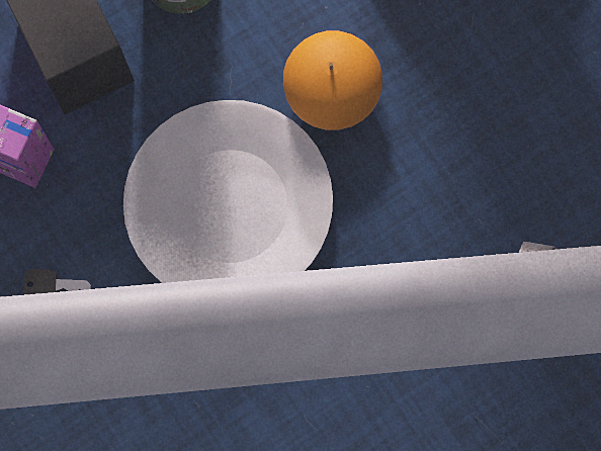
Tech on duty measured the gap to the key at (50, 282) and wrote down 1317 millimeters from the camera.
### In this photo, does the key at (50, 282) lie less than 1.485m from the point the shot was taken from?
yes

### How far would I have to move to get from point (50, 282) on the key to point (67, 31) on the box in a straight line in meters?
0.134m

